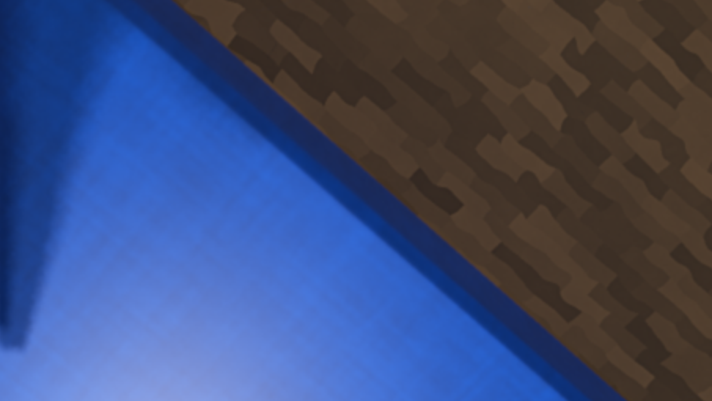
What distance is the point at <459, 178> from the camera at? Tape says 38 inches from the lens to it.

38 inches

